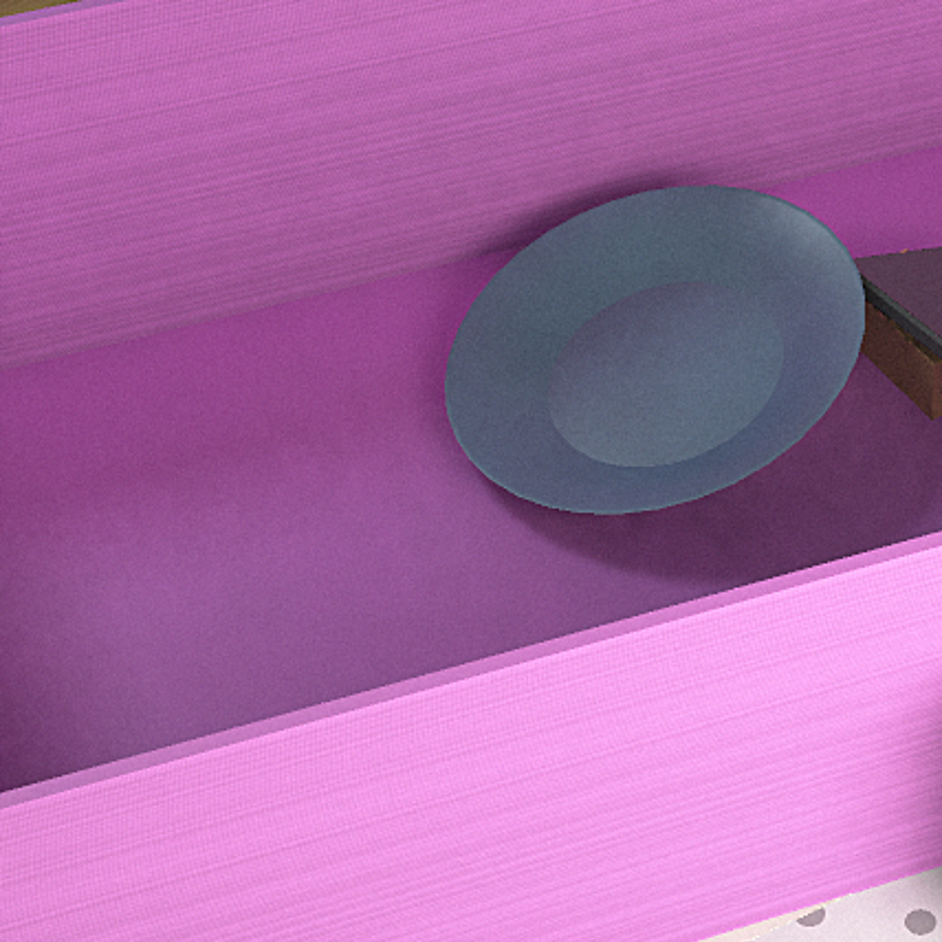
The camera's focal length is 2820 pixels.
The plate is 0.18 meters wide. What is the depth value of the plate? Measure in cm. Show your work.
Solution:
Actual size = 18.0 cm (your figure)
Endpoints: (455, 429), (855, 269)
Size in pixels = sqrt((855 - 455)^2 + (429 - 269)^2) = 431 px
Depth = focal length * actual size / size in pixels = 2820 * 18.0 / 431 = 117.8 cm
